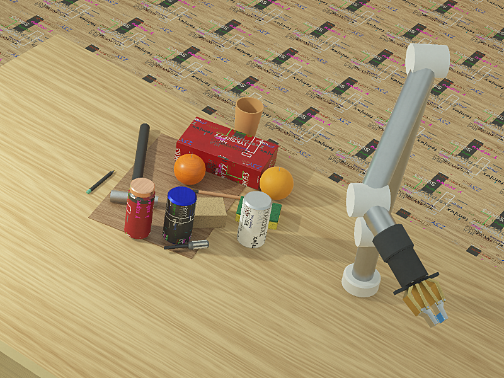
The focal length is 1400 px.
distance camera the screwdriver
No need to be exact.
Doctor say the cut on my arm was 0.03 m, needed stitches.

It's about 3.1 m away.

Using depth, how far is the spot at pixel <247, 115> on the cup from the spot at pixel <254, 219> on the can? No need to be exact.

My estimate is 0.4 m.

